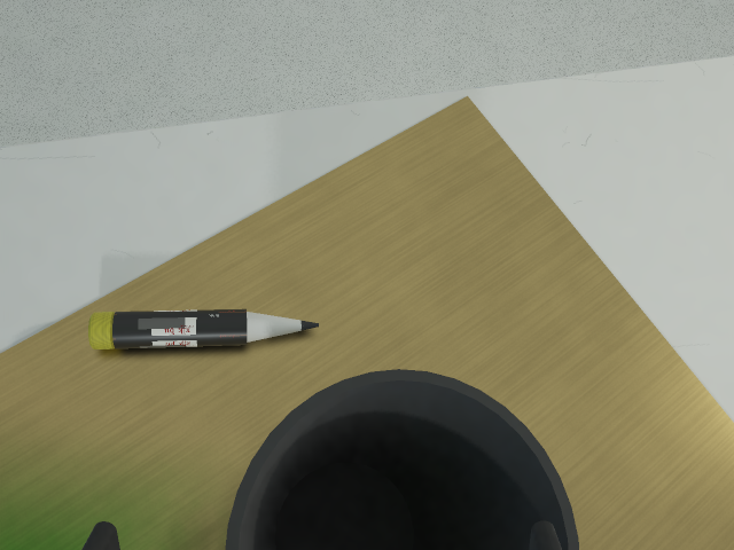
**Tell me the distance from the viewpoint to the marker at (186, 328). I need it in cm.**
roughly 26.7cm

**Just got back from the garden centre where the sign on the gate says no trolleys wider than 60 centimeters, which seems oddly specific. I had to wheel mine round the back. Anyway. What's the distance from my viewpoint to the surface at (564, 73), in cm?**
roughly 129.4cm

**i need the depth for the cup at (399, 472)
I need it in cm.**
roughly 25.7cm

